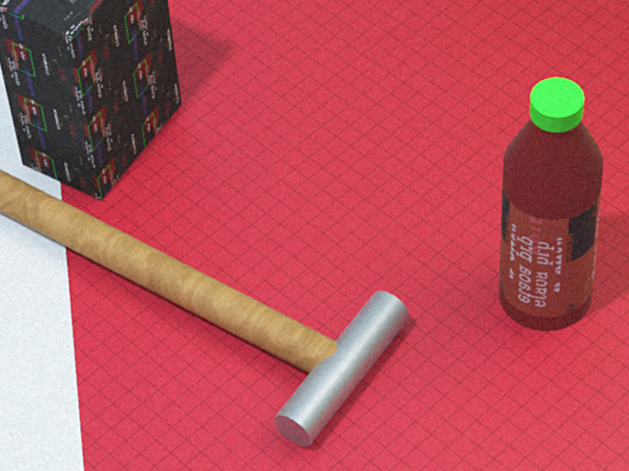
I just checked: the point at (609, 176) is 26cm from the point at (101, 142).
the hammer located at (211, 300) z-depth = 110cm
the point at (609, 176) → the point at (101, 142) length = 26cm
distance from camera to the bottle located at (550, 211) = 104cm
